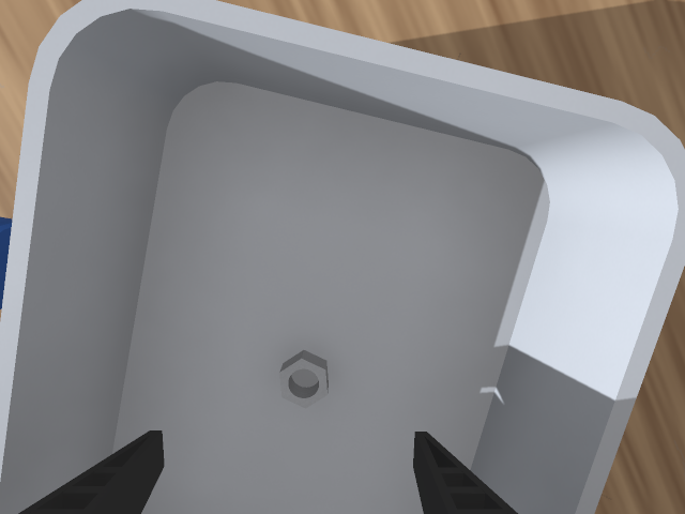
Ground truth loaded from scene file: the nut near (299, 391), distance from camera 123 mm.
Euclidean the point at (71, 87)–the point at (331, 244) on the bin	68 mm
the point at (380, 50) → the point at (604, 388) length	72 mm
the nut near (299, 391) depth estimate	123 mm
